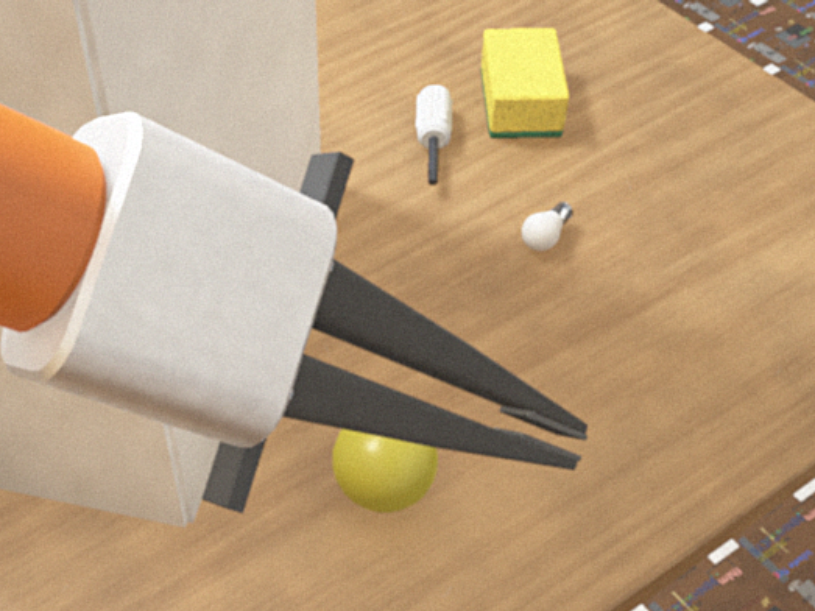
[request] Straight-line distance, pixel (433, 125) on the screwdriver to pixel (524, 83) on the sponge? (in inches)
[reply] 3 inches
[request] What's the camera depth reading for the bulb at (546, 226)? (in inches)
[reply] 32.6 inches
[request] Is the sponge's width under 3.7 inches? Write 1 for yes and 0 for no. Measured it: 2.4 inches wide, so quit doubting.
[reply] 1
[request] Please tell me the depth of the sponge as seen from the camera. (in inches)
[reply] 35.8 inches
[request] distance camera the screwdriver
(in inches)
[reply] 35.6 inches
